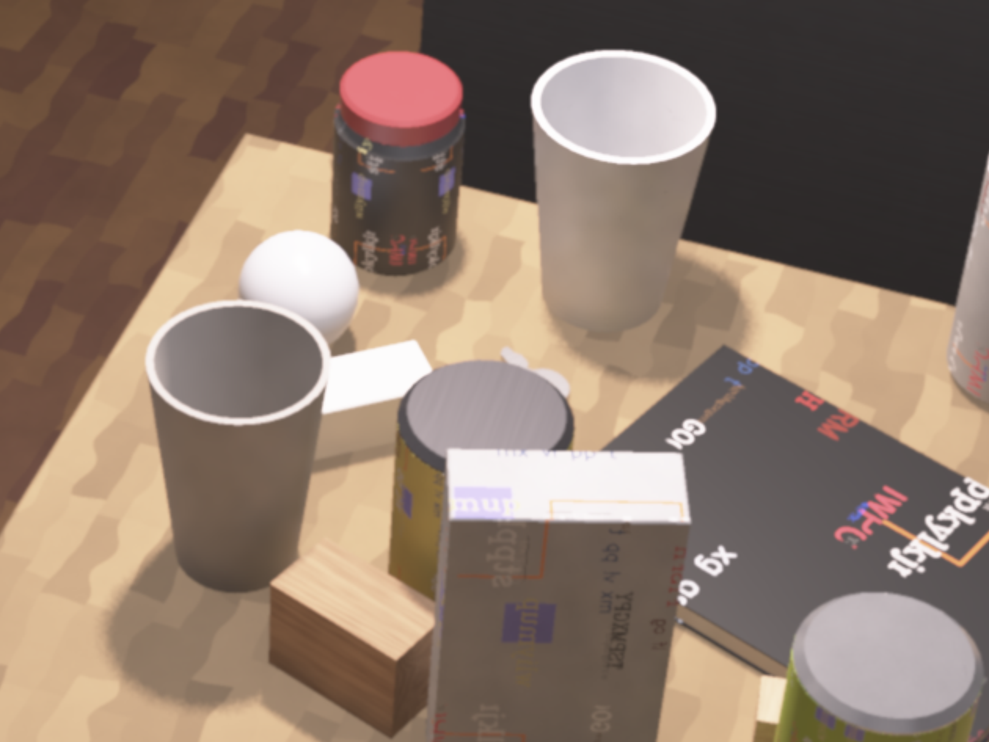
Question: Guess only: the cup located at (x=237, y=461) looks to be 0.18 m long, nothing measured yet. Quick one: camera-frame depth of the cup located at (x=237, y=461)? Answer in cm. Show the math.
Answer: Real size ≈ 12.7 cm
Edges: (238, 301), (238, 592)
Apparent size = 592 − 301 = 291 px
Focal length ≈ 3140 px
Distance from the camera = focal length × real size ÷ apparent size = 3140 × 12.7 ÷ 291 = 137.0 cm
